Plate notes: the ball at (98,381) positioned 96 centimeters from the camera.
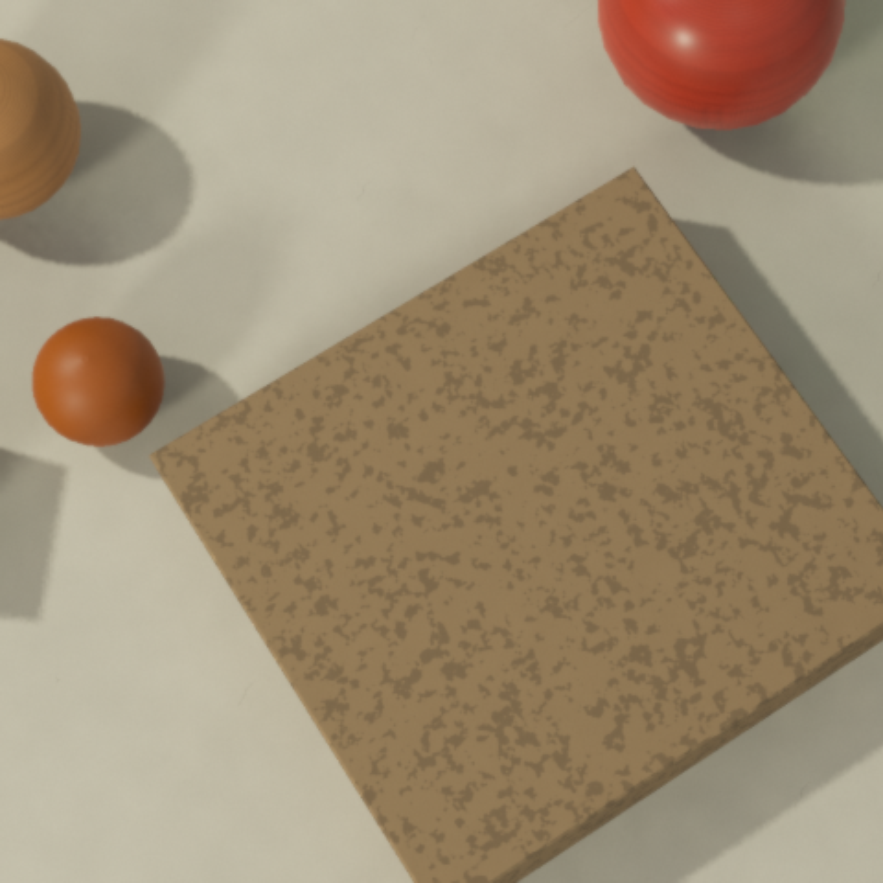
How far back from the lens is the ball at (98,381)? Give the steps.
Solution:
Distance = 96.0 cm (your figure)
So the depth is 96.0 cm.
